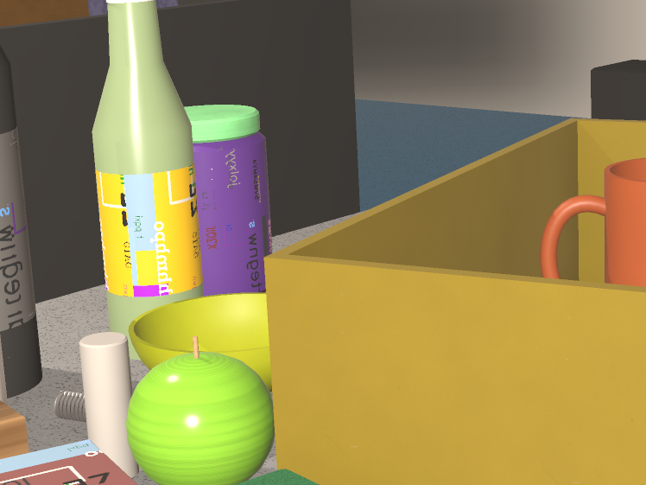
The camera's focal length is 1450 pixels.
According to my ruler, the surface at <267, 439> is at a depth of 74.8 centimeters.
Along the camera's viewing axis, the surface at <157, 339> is 95 centimeters out.
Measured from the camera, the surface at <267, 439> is 74.8 centimeters away.
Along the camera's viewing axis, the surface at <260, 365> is 86.7 centimeters out.
